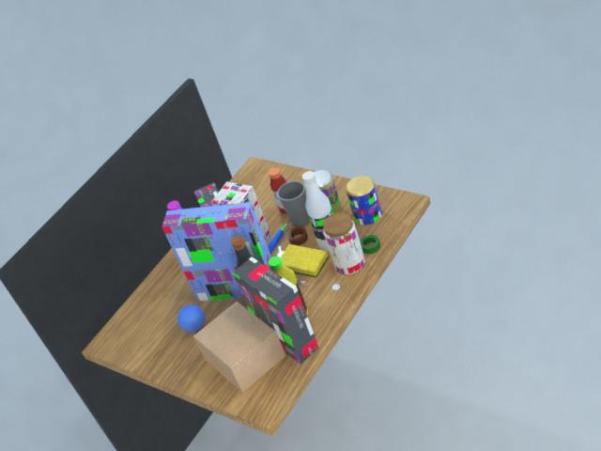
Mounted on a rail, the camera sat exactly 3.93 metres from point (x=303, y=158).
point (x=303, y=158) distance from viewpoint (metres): 3.93
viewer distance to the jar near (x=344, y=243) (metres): 2.22
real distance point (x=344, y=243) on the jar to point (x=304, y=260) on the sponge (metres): 0.15
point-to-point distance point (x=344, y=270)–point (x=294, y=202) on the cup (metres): 0.23
